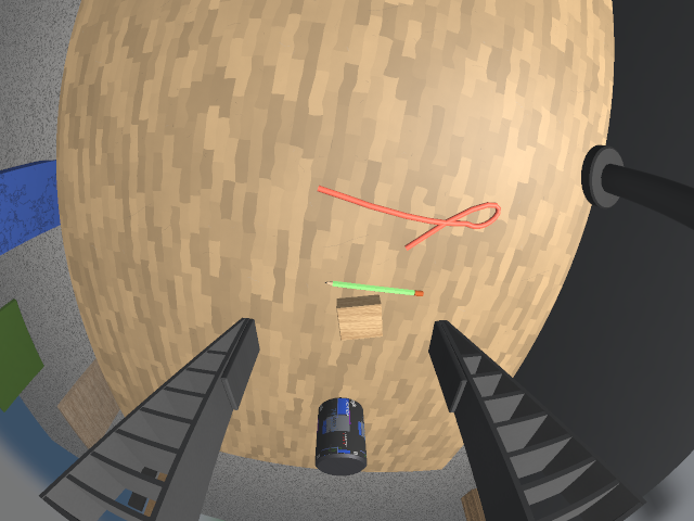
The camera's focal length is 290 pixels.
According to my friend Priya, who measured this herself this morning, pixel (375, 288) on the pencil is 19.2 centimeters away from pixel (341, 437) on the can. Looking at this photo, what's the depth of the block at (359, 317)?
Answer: 29.1 centimeters
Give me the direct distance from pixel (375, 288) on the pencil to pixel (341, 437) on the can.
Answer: 19.2 centimeters
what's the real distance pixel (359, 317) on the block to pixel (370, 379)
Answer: 12 centimeters
